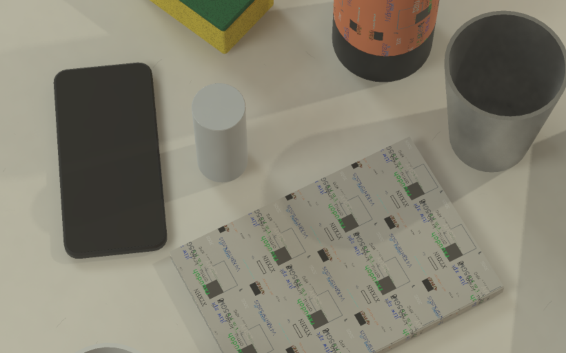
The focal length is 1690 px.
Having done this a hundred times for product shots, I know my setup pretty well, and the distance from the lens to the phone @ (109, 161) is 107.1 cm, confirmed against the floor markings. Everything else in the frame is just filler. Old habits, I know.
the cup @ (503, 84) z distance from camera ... 107.6 cm
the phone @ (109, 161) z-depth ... 107.1 cm
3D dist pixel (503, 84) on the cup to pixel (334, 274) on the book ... 16.6 cm
